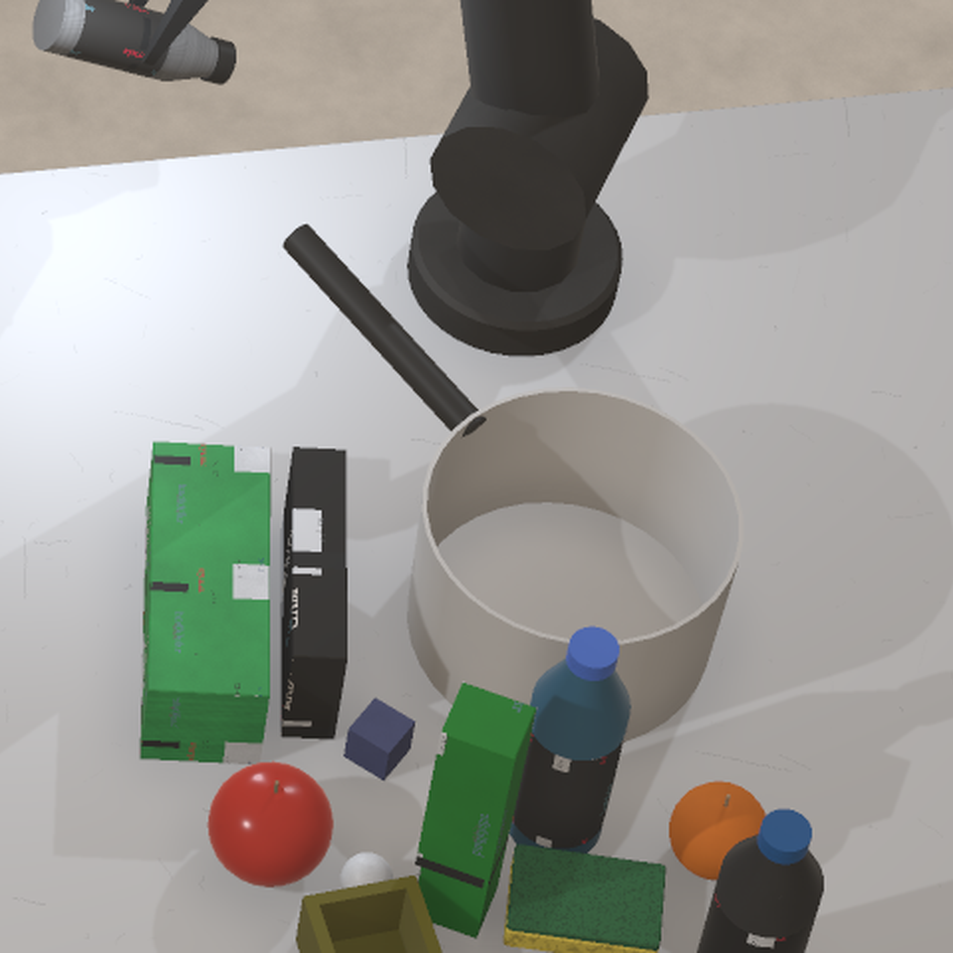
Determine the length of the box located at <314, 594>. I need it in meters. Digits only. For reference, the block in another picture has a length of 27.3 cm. 0.18
